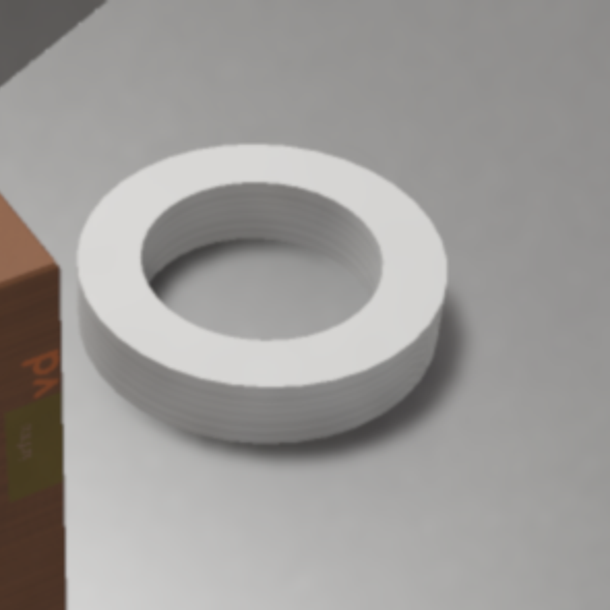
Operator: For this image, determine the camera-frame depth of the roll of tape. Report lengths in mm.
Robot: 586 mm
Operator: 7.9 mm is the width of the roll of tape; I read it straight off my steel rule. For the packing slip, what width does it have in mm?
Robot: About 112 mm, going by the photo. Is 7.9 mm a typo?
